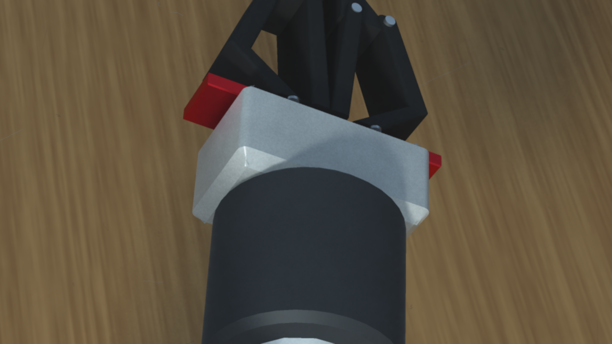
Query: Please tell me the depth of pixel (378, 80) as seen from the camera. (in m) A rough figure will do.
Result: Roughly 0.7 m.
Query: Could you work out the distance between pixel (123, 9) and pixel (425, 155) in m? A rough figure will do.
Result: About 0.49 m, straight-line.
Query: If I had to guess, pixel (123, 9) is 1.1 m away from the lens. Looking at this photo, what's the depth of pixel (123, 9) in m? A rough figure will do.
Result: Approximately 1.11 m.
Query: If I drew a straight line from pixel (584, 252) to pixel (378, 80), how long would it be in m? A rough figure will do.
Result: They're about 0.33 m apart.
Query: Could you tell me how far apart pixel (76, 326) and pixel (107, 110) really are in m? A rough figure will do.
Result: My estimate is 0.15 m.
